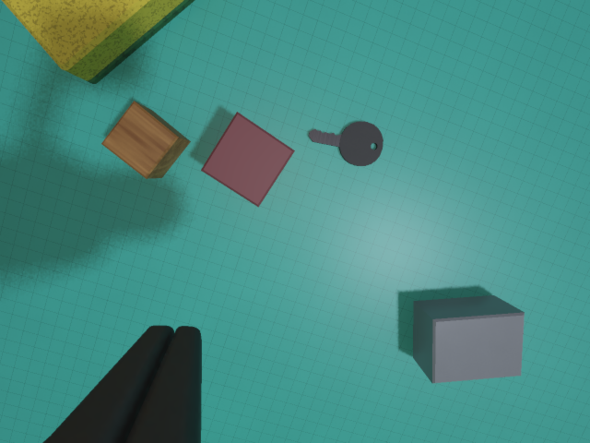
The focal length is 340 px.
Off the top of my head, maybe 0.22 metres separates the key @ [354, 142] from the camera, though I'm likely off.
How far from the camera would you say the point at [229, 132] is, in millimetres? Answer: Depth: 161 mm.
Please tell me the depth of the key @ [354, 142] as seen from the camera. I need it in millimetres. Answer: The camera is 195 mm from the key @ [354, 142].
